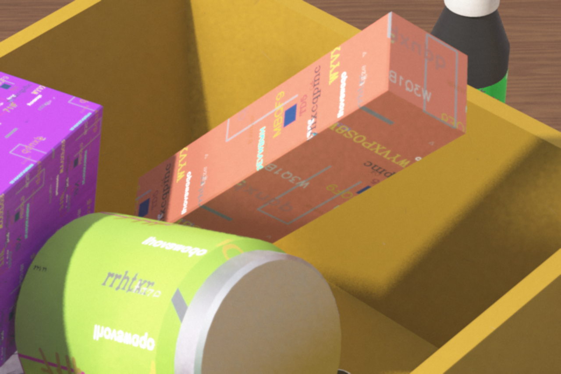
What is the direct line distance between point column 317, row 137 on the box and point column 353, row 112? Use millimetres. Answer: ~24 mm
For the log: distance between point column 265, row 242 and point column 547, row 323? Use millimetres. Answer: ~129 mm
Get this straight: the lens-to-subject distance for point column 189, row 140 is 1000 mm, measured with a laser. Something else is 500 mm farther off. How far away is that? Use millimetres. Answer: 1500 mm
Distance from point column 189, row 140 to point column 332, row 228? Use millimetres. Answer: ~102 mm
